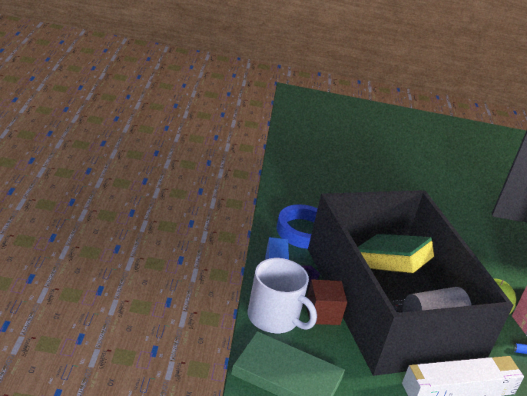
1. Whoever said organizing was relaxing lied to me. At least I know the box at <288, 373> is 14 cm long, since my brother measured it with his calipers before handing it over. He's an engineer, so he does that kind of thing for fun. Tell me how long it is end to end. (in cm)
14 cm
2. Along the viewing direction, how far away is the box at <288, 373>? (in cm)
101.4 cm
